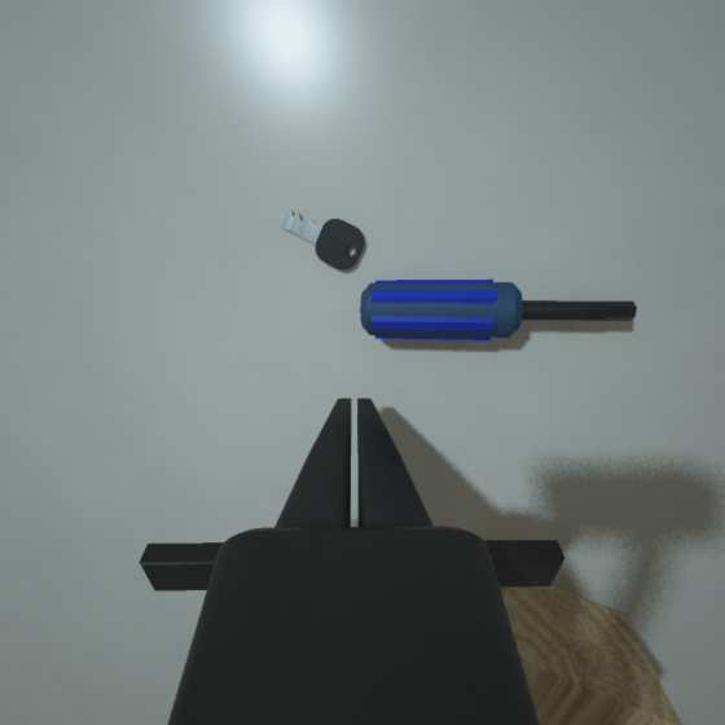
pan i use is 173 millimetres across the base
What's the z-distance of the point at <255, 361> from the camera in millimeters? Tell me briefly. About 193 millimetres.
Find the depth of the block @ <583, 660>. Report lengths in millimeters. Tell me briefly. Somewhere near 159 millimetres.
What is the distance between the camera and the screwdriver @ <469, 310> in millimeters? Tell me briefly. Maybe 147 millimetres.
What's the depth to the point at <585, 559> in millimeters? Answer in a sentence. It's about 188 millimetres away.
